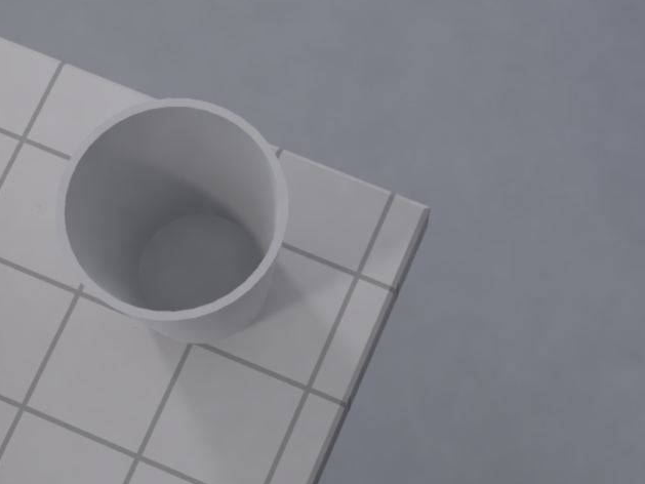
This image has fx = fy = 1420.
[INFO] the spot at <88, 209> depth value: 489 millimetres.
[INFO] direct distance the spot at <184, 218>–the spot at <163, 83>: 994 millimetres.
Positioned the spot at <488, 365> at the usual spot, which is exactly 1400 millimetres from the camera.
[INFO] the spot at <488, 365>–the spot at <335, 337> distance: 888 millimetres.
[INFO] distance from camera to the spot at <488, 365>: 1400 millimetres.
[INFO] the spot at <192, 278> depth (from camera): 534 millimetres.
